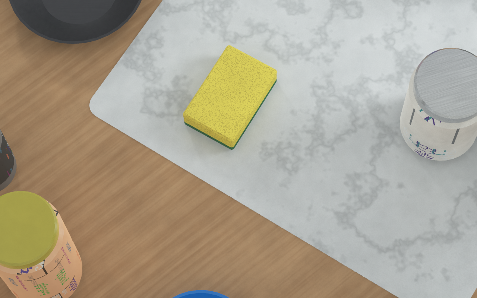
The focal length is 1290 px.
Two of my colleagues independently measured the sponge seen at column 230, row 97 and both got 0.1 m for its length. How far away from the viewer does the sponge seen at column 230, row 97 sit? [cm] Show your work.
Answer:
Actual span = 10.0 cm (given)
Edges: (205, 135), (254, 58)
Span in the image = sqrt((254 - 205)^2 + (135 - 58)^2) = 91 px
Depth = focal length * actual span / span in the image = 1290 * 10.0 / 91 = 141.8 cm
